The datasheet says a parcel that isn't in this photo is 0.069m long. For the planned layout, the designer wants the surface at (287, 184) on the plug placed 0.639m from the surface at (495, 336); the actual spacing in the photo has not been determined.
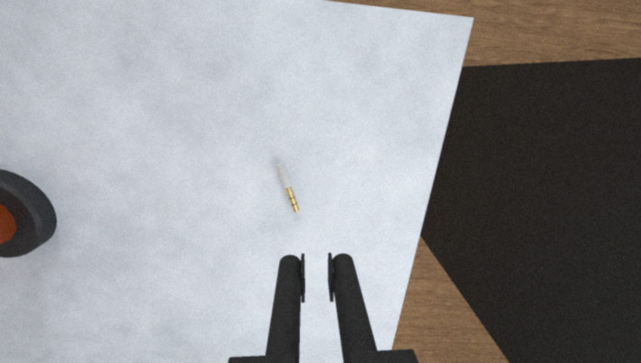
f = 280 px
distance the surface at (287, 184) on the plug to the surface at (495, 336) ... 0.716m
